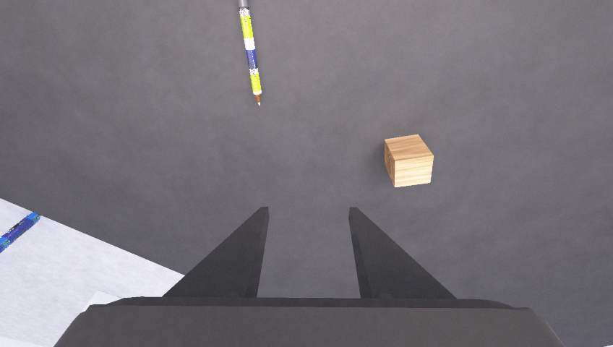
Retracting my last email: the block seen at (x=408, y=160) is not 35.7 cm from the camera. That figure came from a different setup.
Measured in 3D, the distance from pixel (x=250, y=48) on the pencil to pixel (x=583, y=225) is 55.9 cm.
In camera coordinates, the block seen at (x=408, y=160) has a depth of 26.6 cm.
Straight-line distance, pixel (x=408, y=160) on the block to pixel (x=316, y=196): 14.5 cm.
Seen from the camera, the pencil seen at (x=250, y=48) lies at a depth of 23.9 cm.
